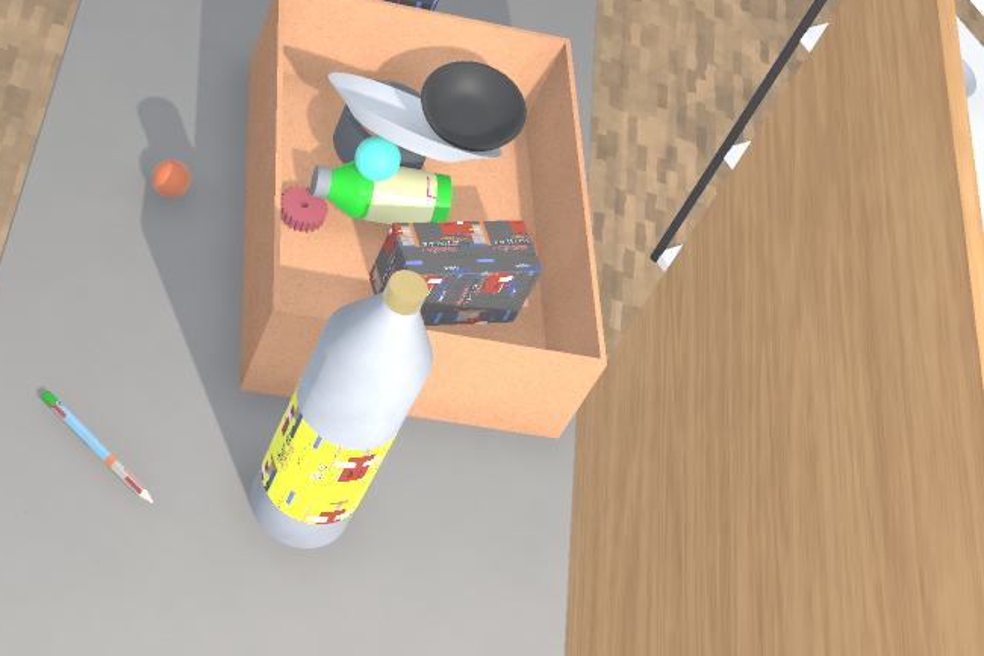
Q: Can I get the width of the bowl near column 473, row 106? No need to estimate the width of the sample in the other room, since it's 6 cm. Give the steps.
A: Depth: about 189.3 cm
Edge pixels: (421, 106), (524, 106)
Size in pixels = 524 - 421 = 103 px
Focal length: about 1960 px
Real size = depth * size in pixels / focal length = 189.3 * 103 / 1960 = 9.9 cm
